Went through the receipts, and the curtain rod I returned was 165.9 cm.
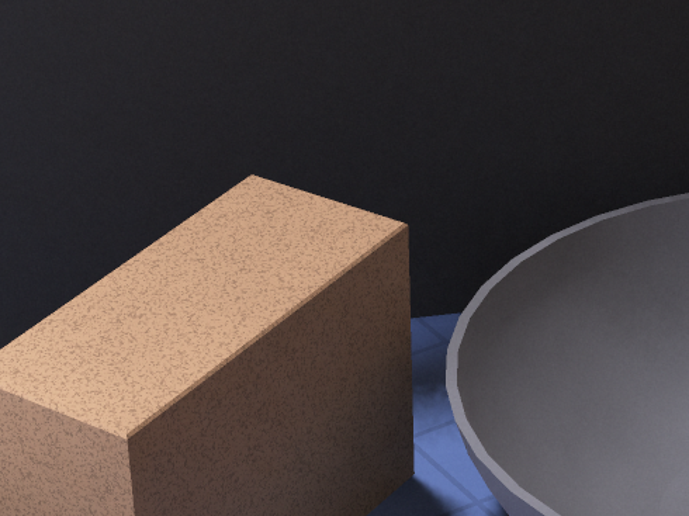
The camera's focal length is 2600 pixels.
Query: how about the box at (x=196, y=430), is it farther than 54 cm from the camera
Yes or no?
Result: yes
